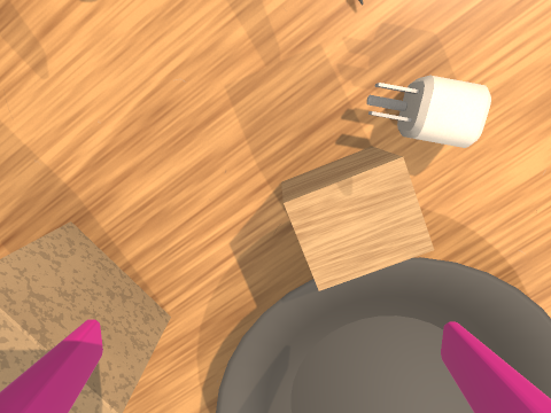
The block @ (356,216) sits 0.169 metres from the camera.
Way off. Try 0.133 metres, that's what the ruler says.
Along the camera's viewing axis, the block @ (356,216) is 0.133 metres out.
